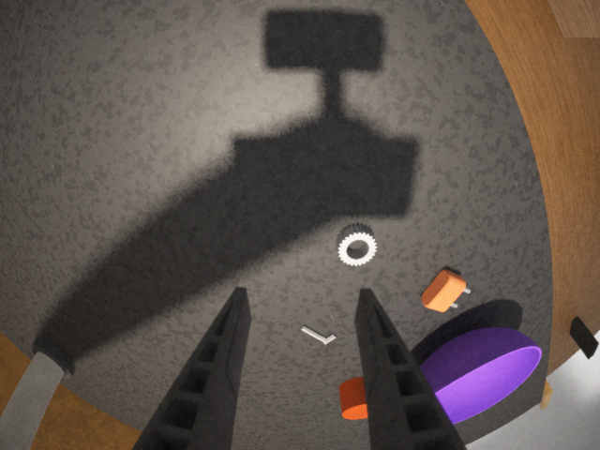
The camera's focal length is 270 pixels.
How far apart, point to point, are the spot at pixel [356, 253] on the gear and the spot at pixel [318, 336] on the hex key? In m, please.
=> 0.096 metres.
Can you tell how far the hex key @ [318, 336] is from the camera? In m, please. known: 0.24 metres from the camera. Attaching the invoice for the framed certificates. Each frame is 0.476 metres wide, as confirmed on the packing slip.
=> 0.24 metres.
